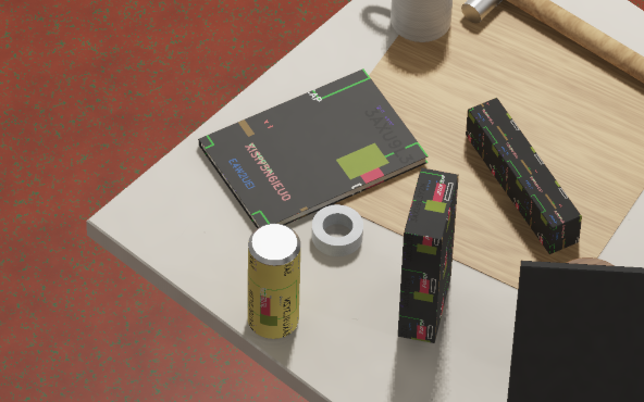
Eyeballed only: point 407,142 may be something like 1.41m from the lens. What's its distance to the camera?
4.27m.
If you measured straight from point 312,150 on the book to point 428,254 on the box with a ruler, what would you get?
Approximately 0.3m.
